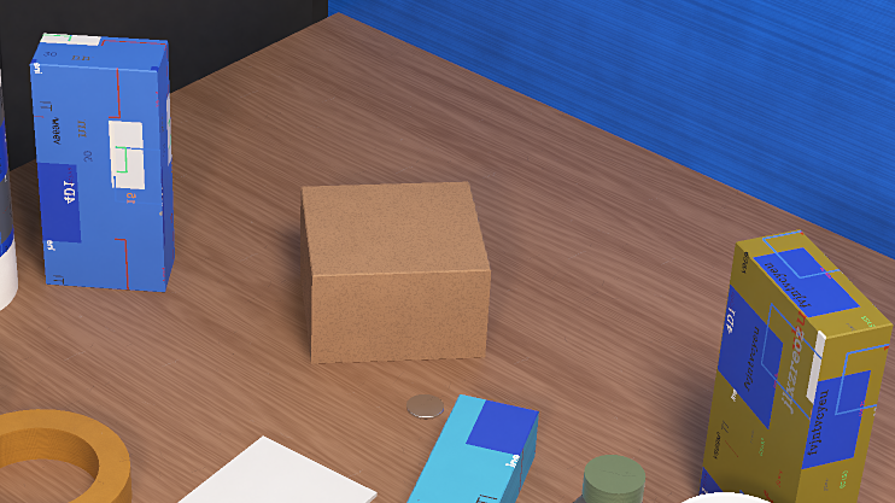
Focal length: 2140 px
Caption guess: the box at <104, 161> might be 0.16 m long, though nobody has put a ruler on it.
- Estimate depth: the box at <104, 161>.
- 1.38 m
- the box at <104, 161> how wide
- 0.09 m
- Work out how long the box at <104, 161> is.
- 0.17 m
